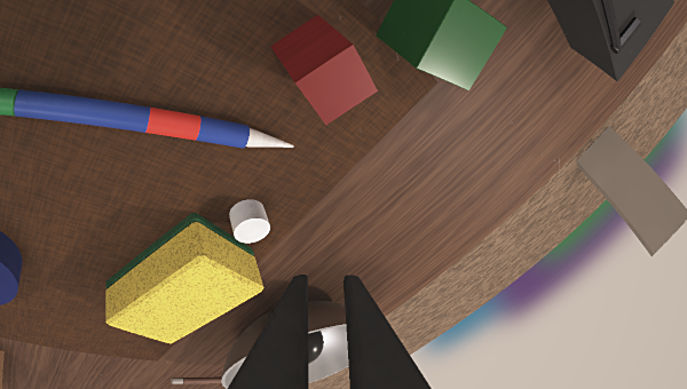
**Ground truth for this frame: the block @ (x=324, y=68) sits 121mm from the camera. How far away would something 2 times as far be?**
242mm

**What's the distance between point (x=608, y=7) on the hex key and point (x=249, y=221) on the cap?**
215mm

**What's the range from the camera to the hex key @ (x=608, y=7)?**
131mm

